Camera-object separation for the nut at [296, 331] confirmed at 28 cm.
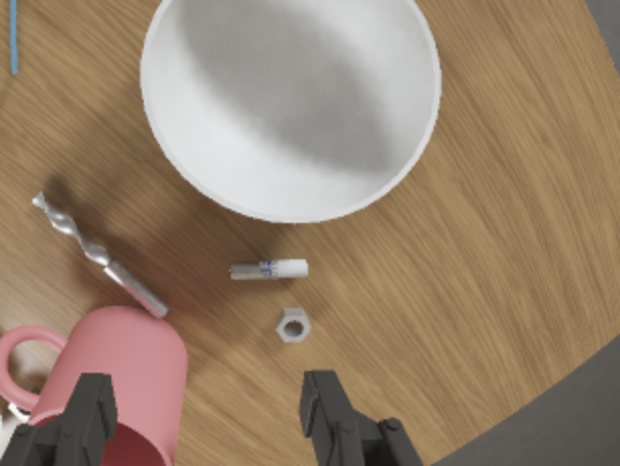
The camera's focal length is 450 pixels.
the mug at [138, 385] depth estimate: 20.4 cm
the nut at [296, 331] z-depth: 28 cm
